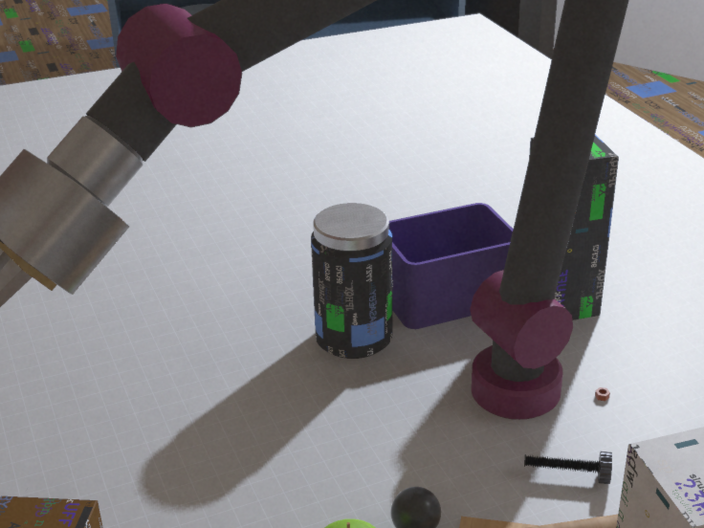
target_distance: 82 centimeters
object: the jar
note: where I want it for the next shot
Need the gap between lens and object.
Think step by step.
Physical size ≈ 16.0 cm
Edge pixels: (351, 203), (351, 358)
Apparent size = 358 - 203 = 155 px
Focal length ≈ 1100 px
Distance = focal length · physical size / apparent size = 1100 · 16.0 / 155 = 113.5 cm
